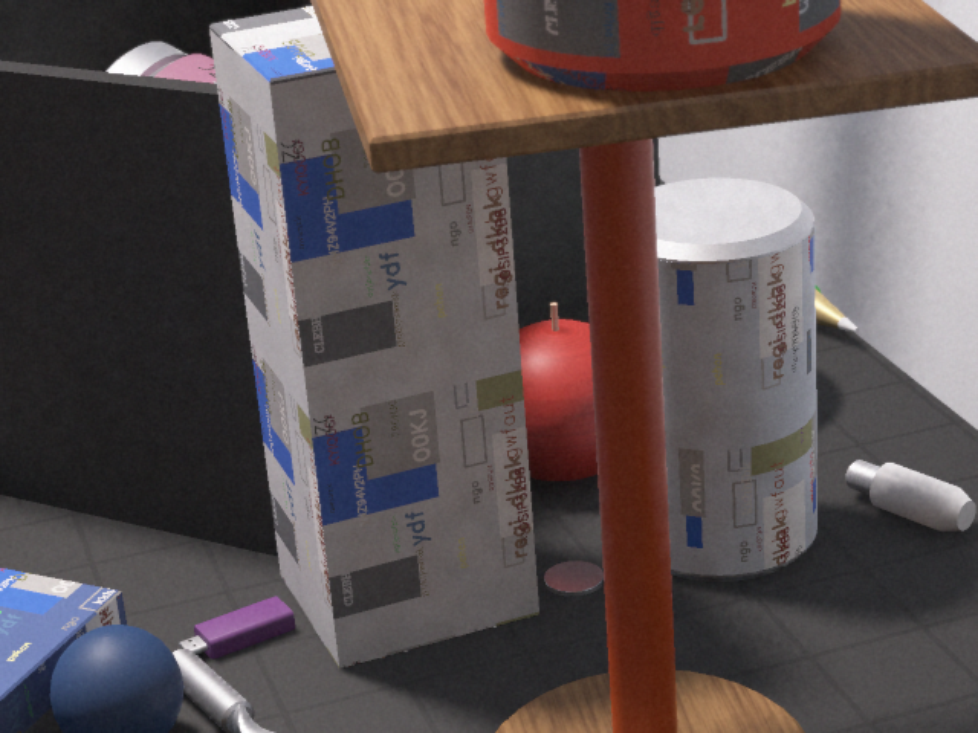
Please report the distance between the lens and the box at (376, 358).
About 664 mm.

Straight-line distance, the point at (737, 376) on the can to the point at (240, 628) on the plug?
About 180 mm.

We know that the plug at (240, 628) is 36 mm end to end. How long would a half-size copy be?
18 mm.

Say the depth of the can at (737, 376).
About 698 mm.

